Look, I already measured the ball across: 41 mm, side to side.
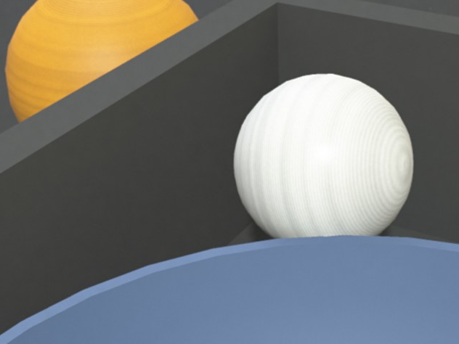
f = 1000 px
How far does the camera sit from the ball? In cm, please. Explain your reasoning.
Real size = 4.1 cm (given)
Edges: (233, 157), (412, 153)
Size in pixels = sqrt((412 - 233)^2 + (157 - 153)^2) = 179 px
Distance from the camera = focal length * real size / size in pixels = 1000 * 4.1 / 179 = 22.9 cm
